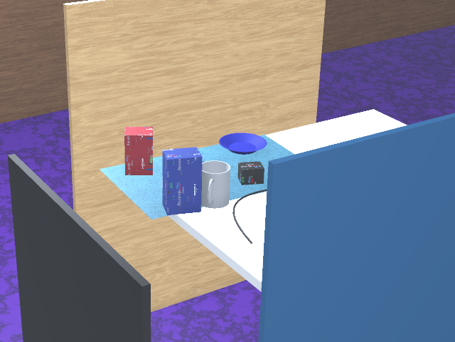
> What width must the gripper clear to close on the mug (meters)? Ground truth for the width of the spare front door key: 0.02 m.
0.07
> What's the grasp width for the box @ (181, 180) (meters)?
0.1
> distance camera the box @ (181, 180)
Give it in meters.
2.33
